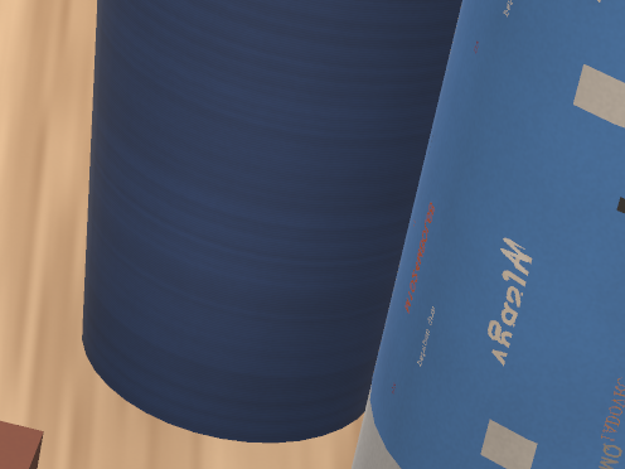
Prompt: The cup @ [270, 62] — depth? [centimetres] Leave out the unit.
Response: 49.9

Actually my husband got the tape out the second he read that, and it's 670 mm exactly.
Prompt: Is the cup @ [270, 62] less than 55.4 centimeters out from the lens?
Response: no

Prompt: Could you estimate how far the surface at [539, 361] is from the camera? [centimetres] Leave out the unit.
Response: 60.8

